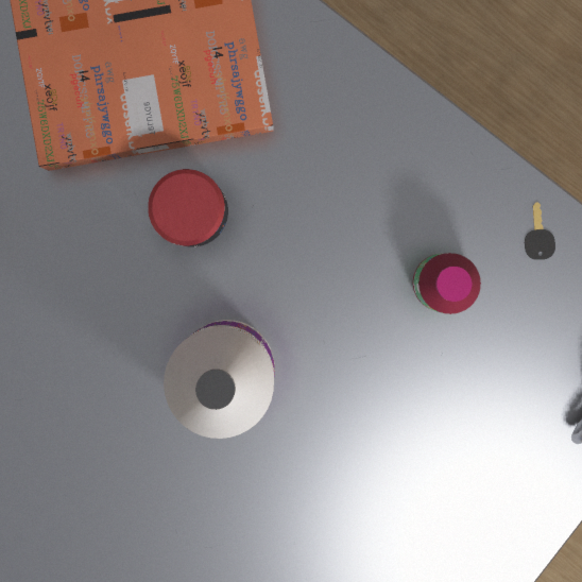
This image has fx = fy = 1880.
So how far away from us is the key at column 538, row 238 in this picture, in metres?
1.73
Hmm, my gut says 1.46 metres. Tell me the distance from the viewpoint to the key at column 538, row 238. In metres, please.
1.73
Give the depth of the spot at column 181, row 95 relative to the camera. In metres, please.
1.66
